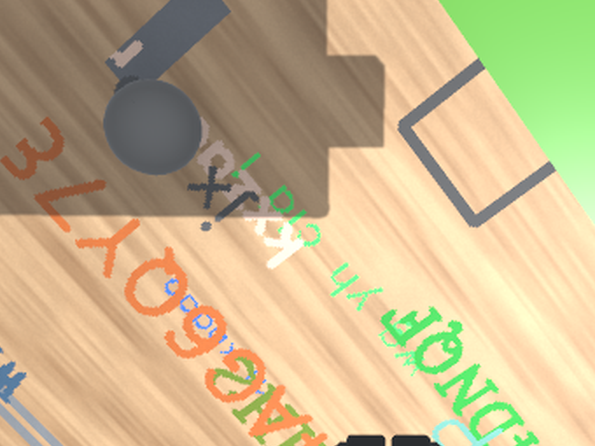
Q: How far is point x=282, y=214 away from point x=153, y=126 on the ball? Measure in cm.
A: Somewhere around 4.9cm.
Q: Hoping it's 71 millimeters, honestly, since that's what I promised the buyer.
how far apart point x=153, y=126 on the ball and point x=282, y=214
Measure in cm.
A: Roughly 4.9cm in a straight line.
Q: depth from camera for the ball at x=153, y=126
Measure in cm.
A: Estimated at 18.2cm.
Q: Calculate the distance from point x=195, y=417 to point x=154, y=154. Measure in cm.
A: About 9.8cm.
